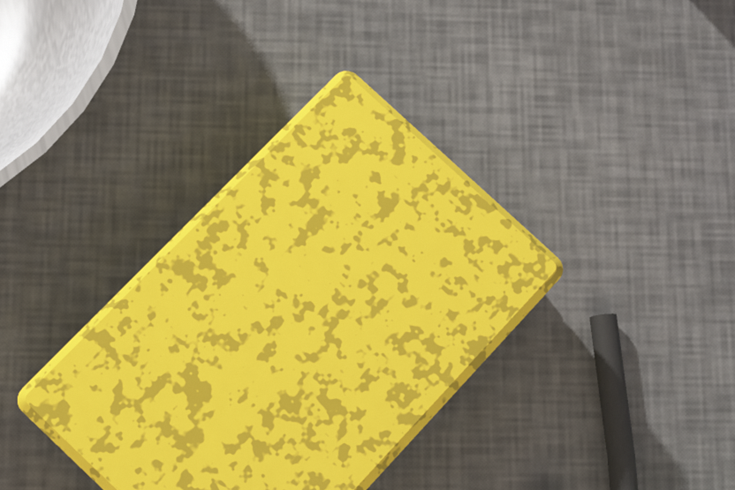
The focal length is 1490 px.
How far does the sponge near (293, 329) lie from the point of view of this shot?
about 331 mm
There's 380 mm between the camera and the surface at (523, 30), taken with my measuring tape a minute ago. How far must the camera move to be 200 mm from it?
180 mm
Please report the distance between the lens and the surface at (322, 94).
about 341 mm
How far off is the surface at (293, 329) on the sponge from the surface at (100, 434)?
about 47 mm
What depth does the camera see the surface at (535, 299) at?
about 336 mm
